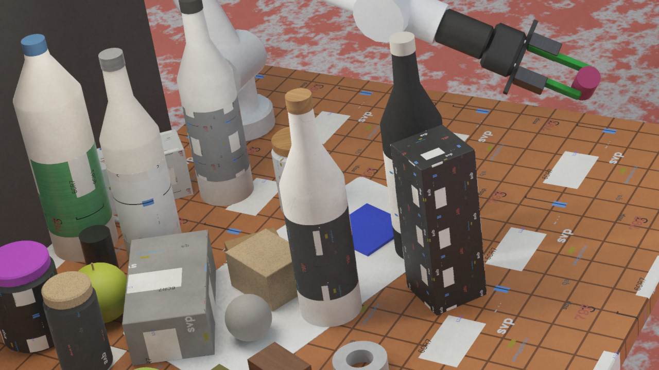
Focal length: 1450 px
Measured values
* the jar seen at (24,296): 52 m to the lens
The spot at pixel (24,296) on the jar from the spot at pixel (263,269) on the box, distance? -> 0.29 m
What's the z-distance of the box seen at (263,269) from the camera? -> 1.77 m
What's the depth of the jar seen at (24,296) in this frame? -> I think there's been a mix-up: it looks like 1.72 m, not 52 m.
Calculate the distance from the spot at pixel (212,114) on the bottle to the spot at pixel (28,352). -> 0.4 m
